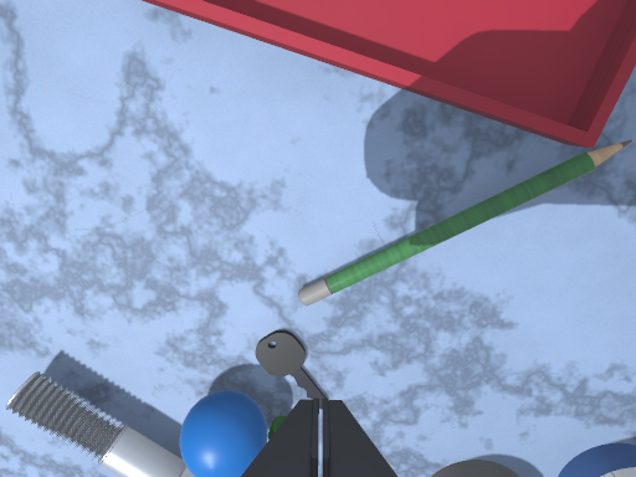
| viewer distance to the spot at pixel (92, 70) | 0.171 metres |
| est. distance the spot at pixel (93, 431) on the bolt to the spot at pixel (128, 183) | 0.119 metres |
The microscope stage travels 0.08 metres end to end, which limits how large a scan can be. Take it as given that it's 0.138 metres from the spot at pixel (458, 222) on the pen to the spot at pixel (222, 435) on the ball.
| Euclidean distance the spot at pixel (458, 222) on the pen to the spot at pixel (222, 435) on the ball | 0.138 metres |
